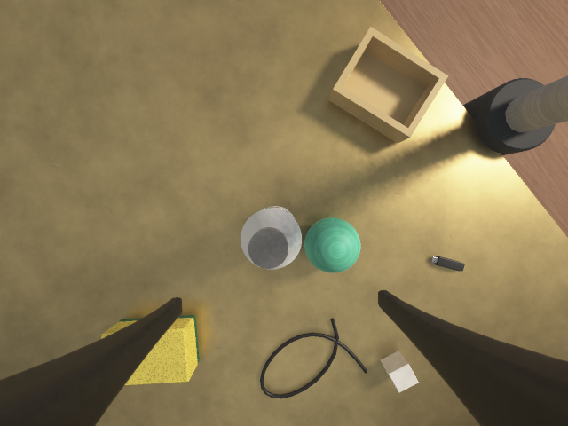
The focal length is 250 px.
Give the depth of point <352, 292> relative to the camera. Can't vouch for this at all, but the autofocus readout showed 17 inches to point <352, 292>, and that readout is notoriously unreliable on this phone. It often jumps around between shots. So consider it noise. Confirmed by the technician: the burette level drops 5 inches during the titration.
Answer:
13.5 inches
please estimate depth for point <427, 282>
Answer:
13.5 inches
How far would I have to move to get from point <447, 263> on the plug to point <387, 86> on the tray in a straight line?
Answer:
9.7 inches
